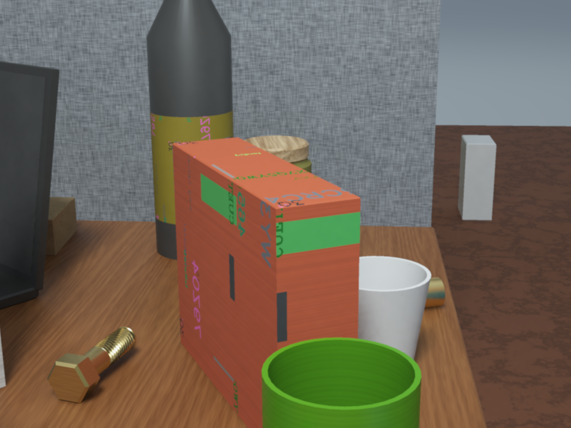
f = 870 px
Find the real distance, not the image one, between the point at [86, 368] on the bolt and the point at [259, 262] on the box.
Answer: Around 17.7 centimeters, point to point.
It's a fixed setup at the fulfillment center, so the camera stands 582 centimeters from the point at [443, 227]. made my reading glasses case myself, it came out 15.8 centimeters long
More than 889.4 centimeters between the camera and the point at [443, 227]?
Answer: no
